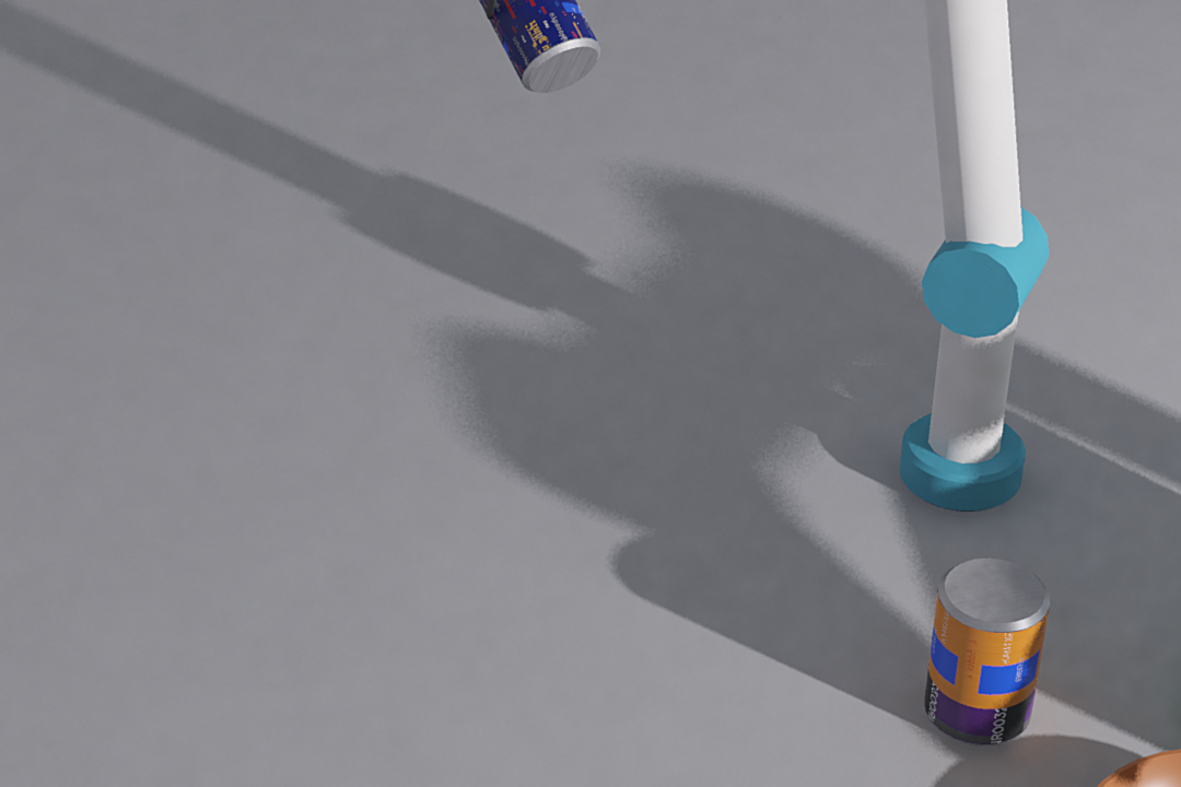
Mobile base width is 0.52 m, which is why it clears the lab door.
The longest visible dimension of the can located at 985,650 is 0.13 m.
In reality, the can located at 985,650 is 0.07 m wide.
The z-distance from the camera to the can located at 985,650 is 1.3 m.
